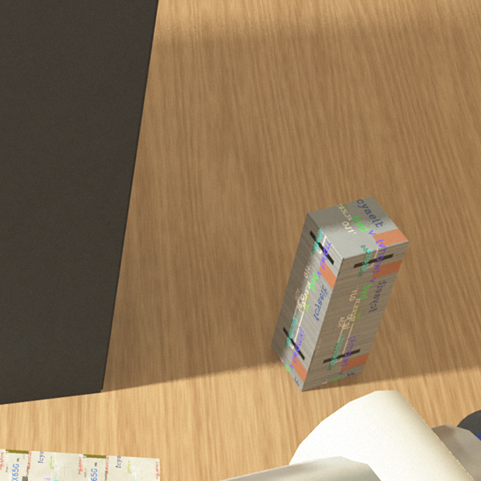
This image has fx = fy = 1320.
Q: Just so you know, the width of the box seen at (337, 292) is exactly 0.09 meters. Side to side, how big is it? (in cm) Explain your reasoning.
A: Real size = 9.0 cm (given)
No estimate is needed, so the answer is 9.0 cm.
